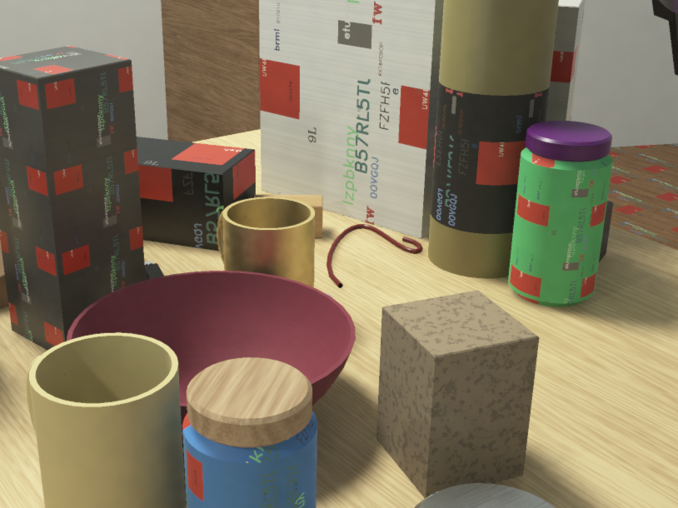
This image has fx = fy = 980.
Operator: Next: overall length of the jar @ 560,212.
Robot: That's around 0.143 m.
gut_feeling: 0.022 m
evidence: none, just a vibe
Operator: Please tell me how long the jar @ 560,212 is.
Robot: Around 0.143 m, longest side.
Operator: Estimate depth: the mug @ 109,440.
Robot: Close to 0.453 m.
